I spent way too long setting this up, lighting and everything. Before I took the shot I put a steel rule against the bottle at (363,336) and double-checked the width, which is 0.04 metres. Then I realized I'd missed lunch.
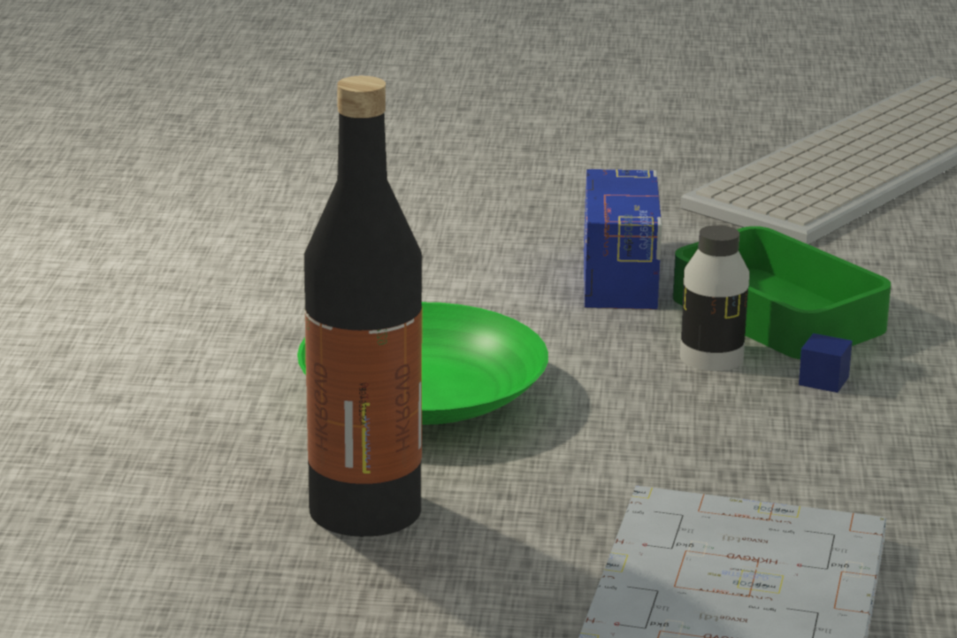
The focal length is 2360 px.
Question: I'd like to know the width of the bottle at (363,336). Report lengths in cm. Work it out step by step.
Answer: True size ≈ 4.0 cm, as given
So the width is 4.0 cm.
